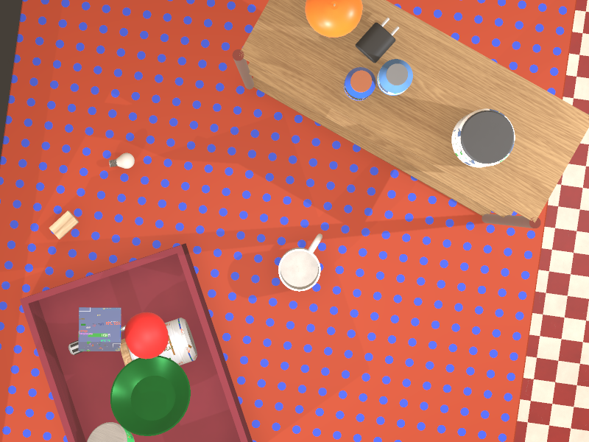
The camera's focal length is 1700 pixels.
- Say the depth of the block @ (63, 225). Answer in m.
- Around 3.1 m.
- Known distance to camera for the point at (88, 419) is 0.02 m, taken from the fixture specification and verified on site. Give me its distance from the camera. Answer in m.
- That 0.02 m doesn't fit this picture. I'd estimate 3.1 m.
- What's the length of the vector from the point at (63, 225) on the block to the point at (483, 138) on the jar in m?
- Straight line: 1 m.
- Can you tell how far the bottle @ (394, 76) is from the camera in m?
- Around 2.4 m.
